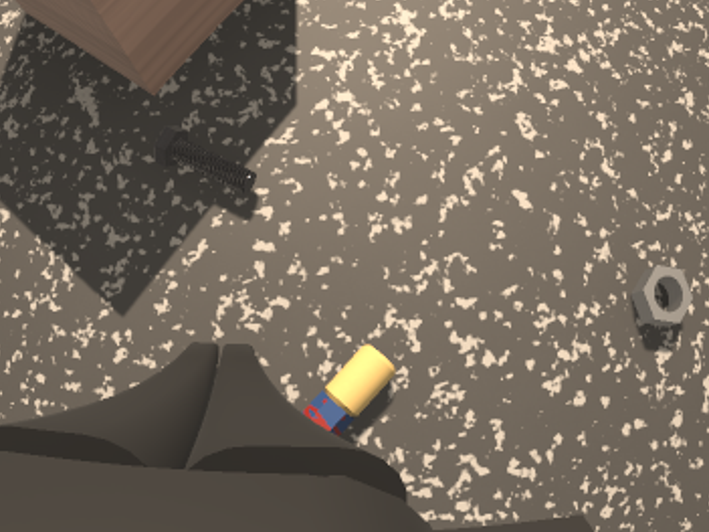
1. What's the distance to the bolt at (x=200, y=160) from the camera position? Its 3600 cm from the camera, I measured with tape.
About 12.7 cm, going by the photo. Is 3600 cm a typo?
